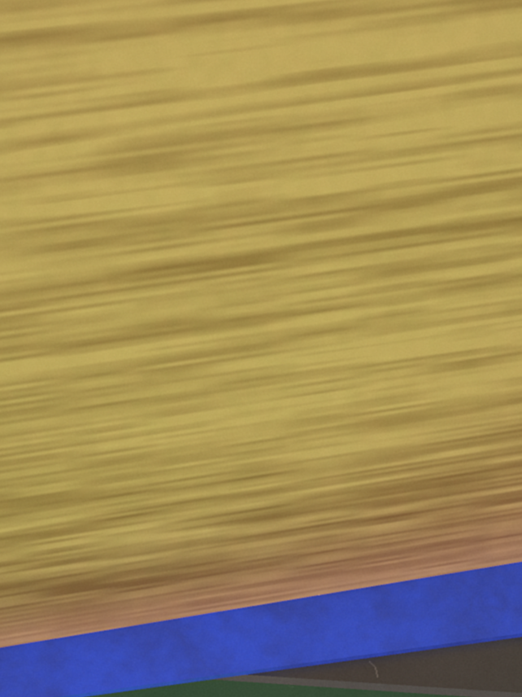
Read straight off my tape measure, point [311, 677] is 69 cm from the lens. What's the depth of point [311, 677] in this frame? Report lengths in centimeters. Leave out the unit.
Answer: 69
